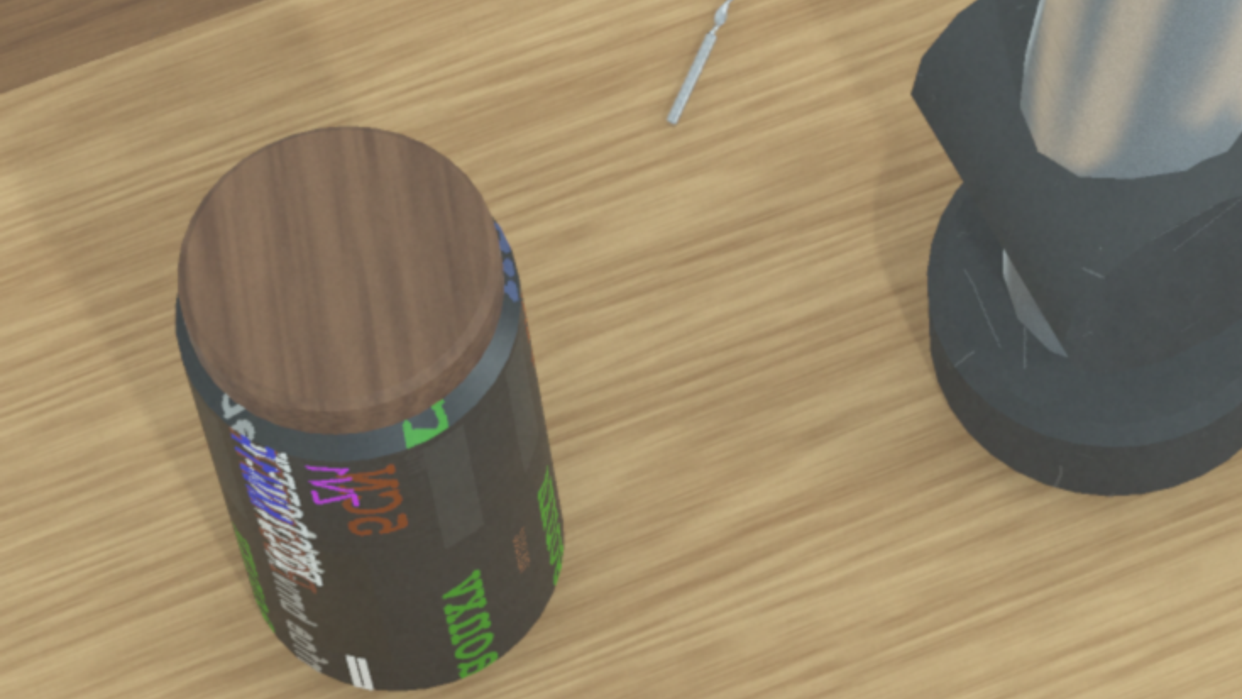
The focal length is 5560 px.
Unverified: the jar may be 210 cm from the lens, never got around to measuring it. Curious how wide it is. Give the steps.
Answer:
Distance: about 119.2 cm
Edge pixels: (209, 449), (536, 367)
Apparent size = sqrt((536 - 209)^2 + (449 - 367)^2) = 337 px
True size = distance * apparent size / focal length = 119.2 * 337 / 5560 = 7.2 cm
